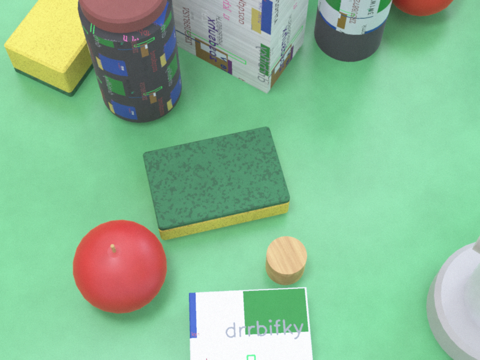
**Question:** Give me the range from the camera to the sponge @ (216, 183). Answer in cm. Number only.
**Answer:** 62.8

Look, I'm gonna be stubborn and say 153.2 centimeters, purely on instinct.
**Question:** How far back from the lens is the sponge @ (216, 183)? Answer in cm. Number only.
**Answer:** 62.8

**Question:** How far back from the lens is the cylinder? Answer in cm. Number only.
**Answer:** 60.2

